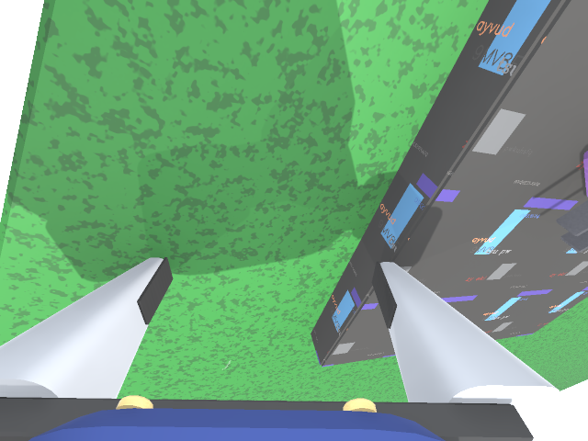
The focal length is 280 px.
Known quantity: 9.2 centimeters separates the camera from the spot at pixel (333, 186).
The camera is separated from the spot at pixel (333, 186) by 9.2 centimeters.
